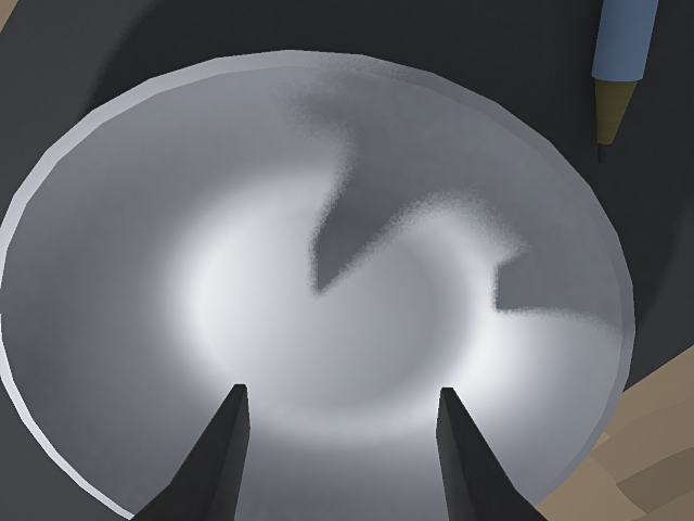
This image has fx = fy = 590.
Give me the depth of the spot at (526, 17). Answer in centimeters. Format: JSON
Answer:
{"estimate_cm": 13.9}
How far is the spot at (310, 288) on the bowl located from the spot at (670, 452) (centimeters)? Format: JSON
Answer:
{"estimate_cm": 14.3}
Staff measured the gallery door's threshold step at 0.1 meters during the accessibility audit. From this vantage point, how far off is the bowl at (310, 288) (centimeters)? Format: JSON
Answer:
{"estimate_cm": 17.2}
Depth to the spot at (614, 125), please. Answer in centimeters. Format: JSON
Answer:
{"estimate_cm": 14.3}
